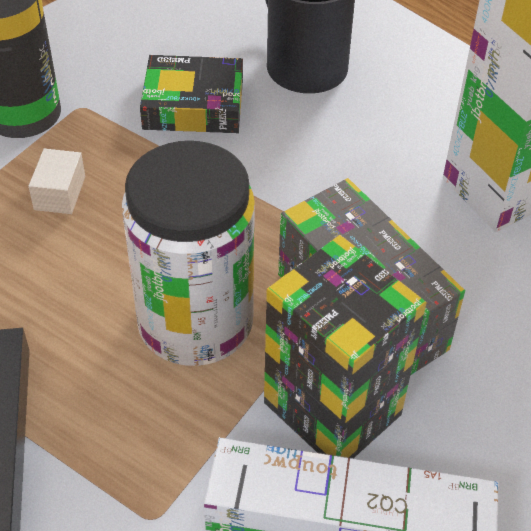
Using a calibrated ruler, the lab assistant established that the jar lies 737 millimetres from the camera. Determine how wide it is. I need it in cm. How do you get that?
Distance from the camera: about 73.7 cm, as given
Edge pixels: (128, 253), (253, 253)
Size in pixels = 253 - 128 = 125 px
Focal length: about 1010 px
Physical size = distance from the camera * size in pixels / focal length = 73.7 * 125 / 1010 = 9.1 cm
